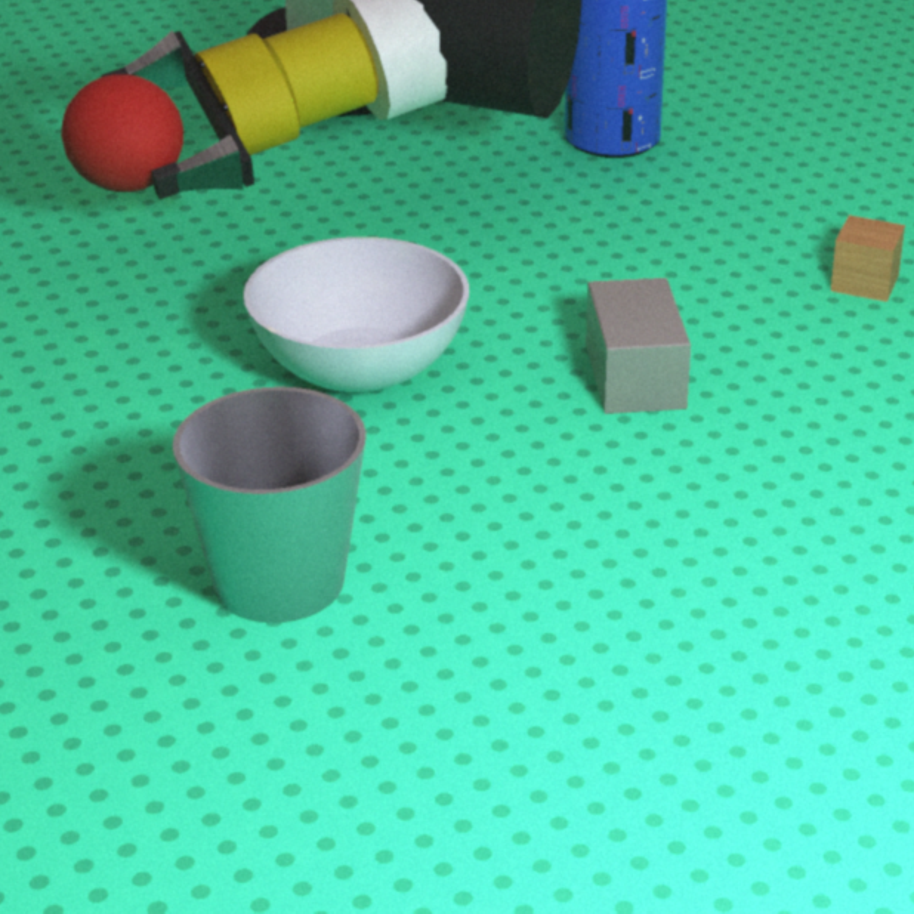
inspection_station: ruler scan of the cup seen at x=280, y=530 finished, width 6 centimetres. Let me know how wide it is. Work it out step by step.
Real span = 6.0 cm, as given
There's nothing to calculate: the width is 6.0 cm.
